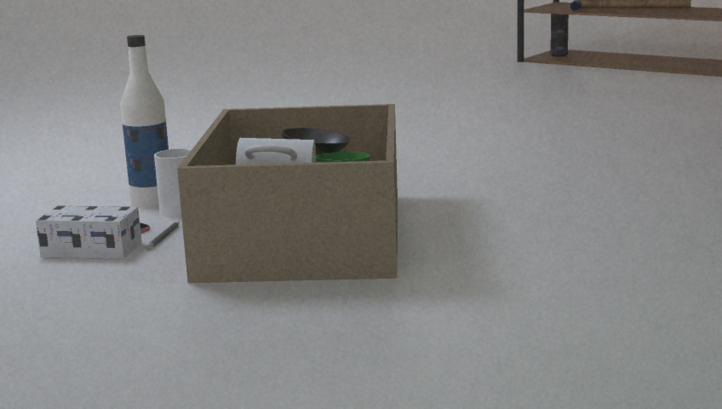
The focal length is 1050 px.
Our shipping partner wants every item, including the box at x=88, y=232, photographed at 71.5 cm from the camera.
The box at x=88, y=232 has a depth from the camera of 160.7 cm.
